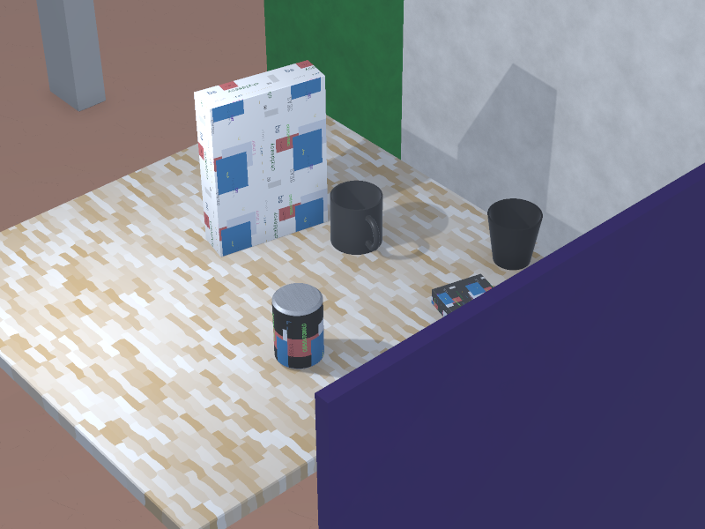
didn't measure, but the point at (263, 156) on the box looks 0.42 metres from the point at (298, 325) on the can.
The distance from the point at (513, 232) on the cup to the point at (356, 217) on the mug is 0.25 metres.
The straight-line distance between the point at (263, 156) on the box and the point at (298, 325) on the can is 0.33 metres.
